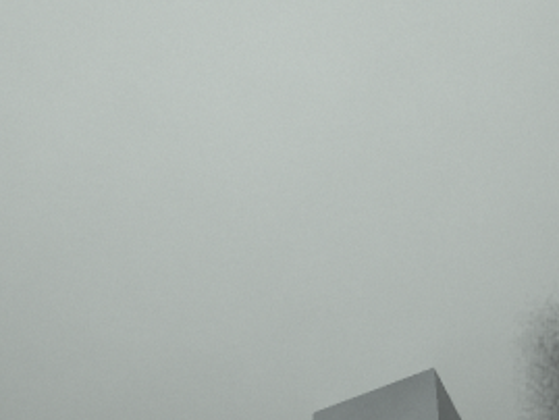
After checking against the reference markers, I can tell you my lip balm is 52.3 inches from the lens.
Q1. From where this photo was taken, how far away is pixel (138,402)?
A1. 10.8 inches.

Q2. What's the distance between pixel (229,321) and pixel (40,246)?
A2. 2.7 inches.

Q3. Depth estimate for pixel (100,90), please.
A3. 9 inches.

